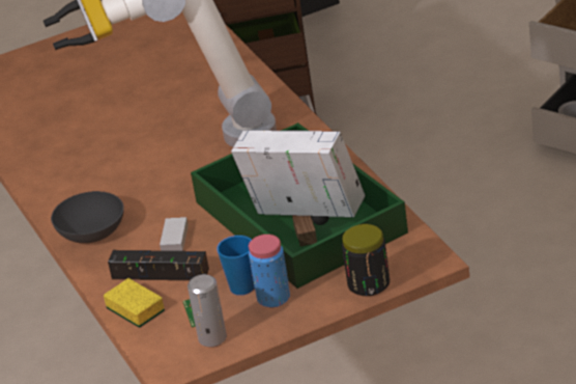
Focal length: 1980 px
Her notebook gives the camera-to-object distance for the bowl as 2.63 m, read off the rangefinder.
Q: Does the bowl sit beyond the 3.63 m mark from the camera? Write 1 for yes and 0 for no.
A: 0
